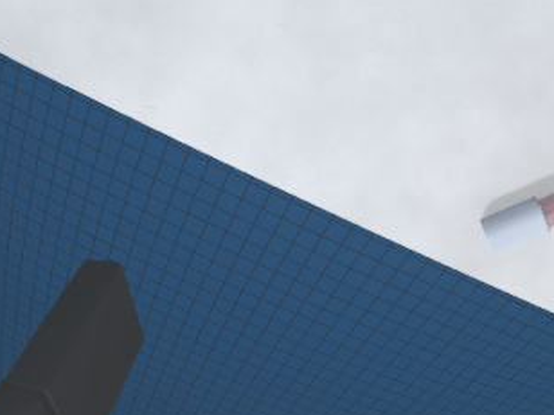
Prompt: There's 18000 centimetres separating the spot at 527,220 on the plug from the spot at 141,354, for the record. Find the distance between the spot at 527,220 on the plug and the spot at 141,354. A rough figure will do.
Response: That 18000 centimetres doesn't fit this picture. I'd estimate 164 centimetres.

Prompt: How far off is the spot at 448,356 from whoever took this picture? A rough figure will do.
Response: 149 centimetres.

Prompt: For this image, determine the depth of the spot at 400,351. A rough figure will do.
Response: 150 centimetres.

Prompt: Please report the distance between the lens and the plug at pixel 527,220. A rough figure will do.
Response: 21 centimetres.

